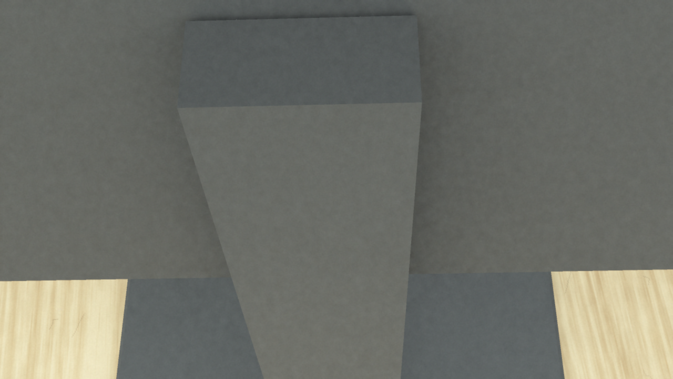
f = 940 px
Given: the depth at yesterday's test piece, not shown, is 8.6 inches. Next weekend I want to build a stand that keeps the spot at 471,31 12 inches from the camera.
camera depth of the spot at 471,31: 9 inches
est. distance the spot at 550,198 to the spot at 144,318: 9.8 inches
